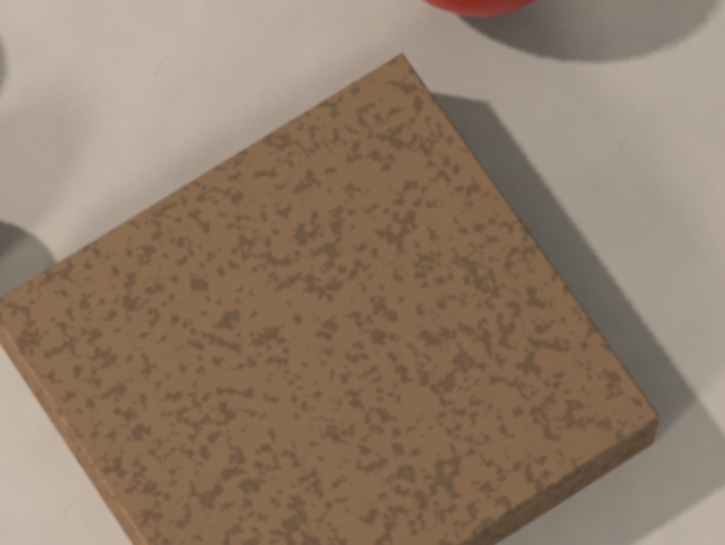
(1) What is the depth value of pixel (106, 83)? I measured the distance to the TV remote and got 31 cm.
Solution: Around 154 cm.
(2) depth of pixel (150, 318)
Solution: Around 148 cm.
